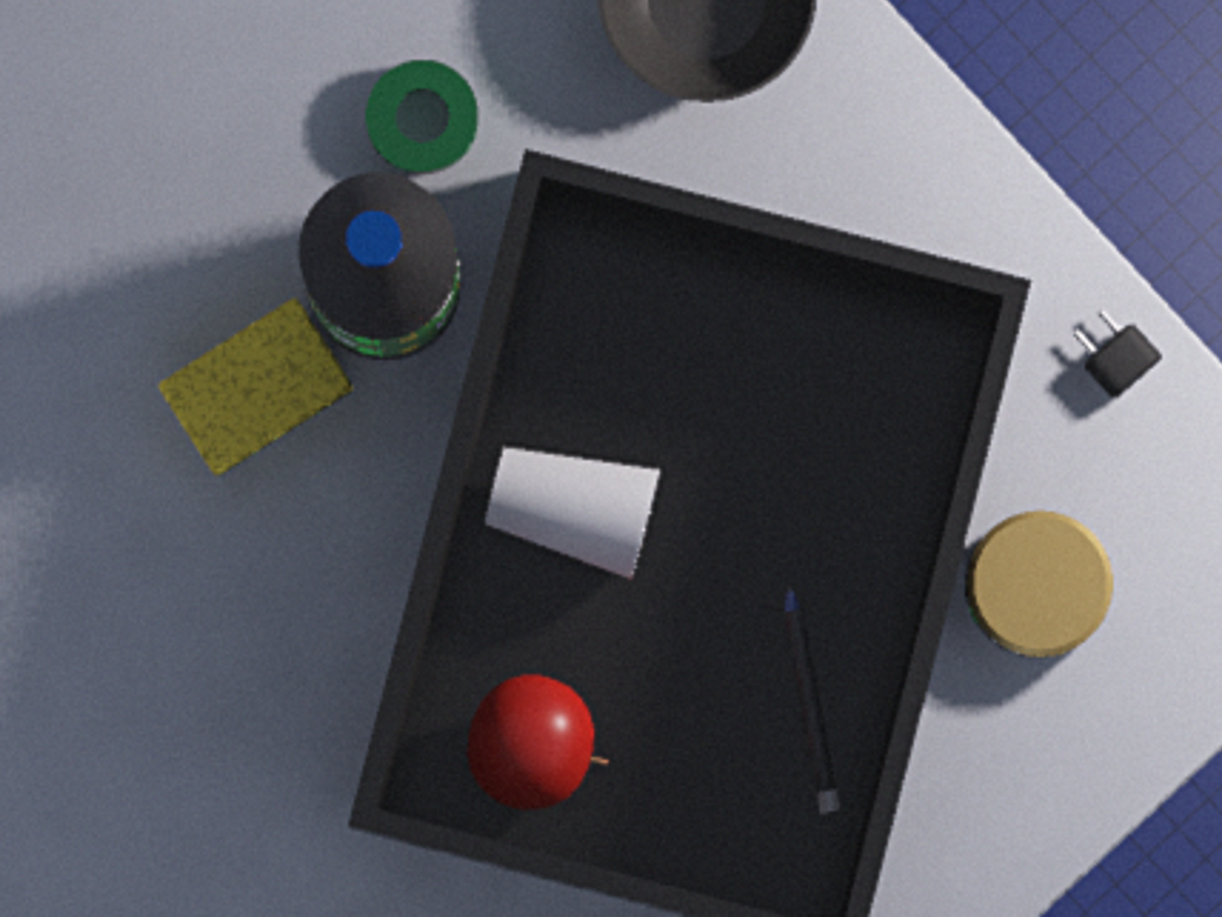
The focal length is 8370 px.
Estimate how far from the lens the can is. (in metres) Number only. 4.86
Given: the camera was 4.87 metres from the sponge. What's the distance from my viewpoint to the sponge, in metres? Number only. 4.87
